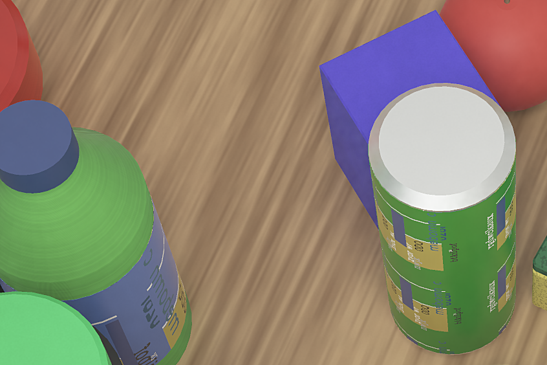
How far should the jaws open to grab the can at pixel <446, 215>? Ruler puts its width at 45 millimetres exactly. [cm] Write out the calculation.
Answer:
Physical span = 4.5 cm (your figure)
No estimate is needed, so the answer is 4.5 cm.
